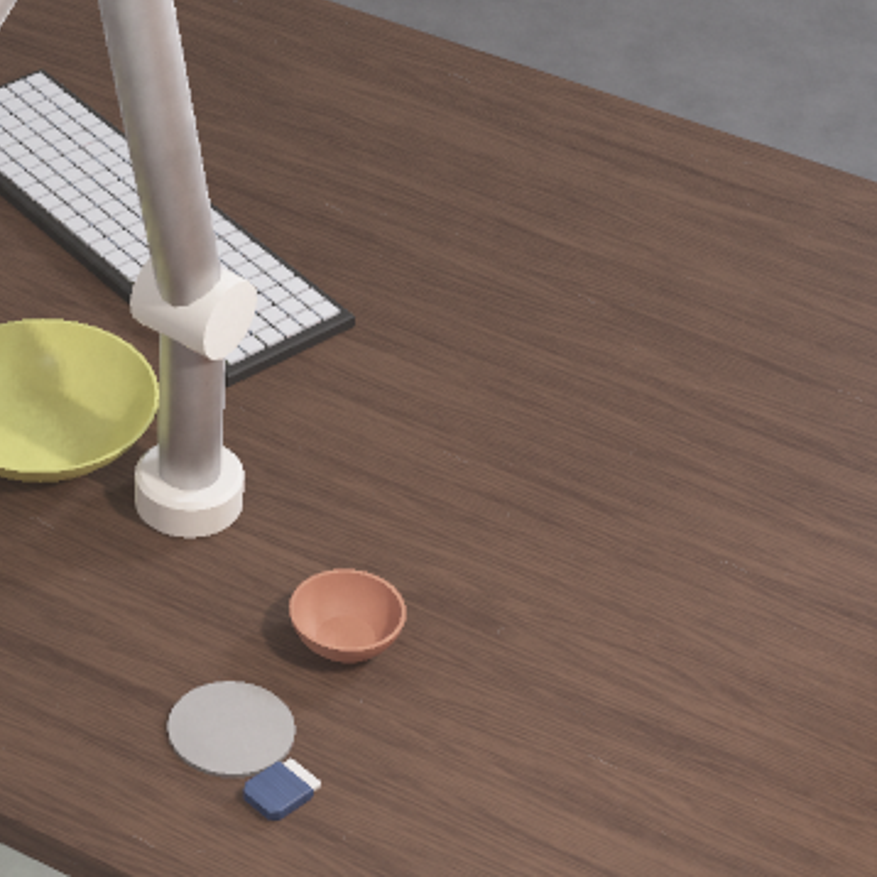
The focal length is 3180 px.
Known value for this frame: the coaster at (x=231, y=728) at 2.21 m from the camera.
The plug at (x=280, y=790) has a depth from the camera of 2.16 m.
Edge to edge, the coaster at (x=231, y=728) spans 0.09 m.
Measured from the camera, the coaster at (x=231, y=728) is 2.21 m away.
